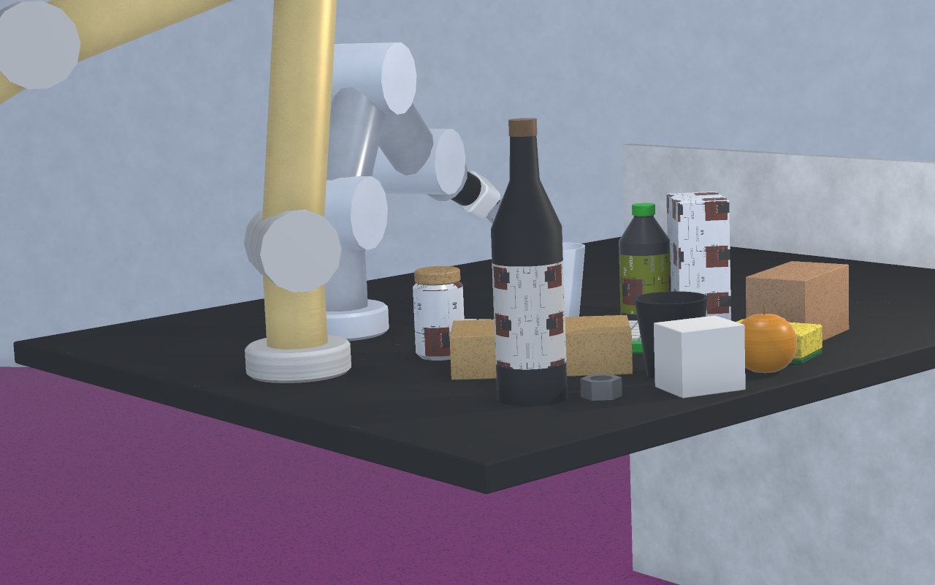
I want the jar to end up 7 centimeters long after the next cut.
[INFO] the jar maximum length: 11 centimeters
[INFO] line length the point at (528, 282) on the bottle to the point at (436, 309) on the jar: 28 centimeters
